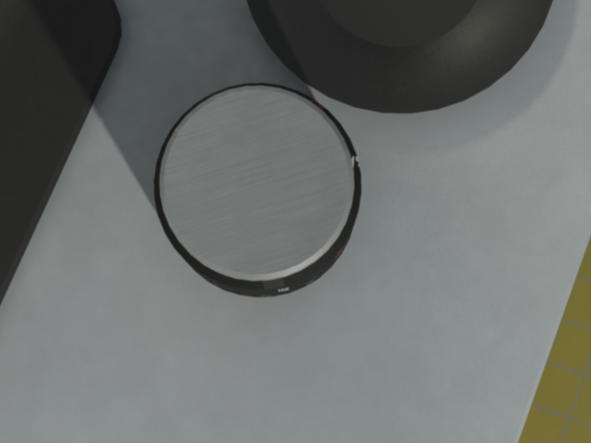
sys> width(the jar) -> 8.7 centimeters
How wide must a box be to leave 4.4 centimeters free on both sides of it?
17.5 centimeters.
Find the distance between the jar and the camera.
96.2 centimeters.
